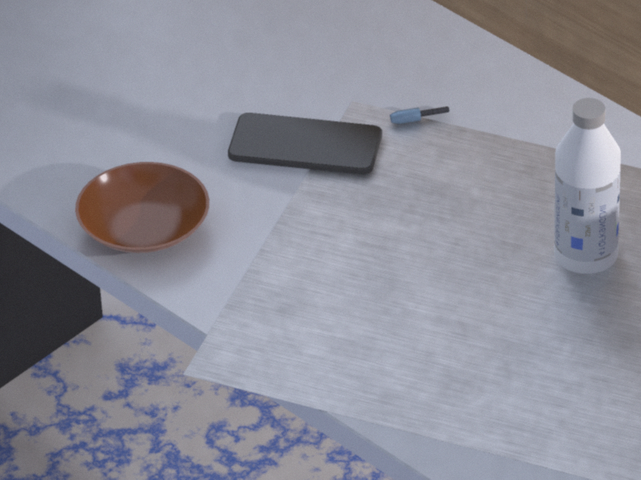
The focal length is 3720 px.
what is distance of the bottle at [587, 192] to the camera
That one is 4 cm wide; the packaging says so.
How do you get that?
Real span = 4.0 cm (given)
Edges: (555, 185), (619, 186)
Span in pixels = sqrt((619 - 555)^2 + (186 - 185)^2) = 64 px
Distance = focal length * real span / span in pixels = 3720 * 4.0 / 64 = 232.5 cm
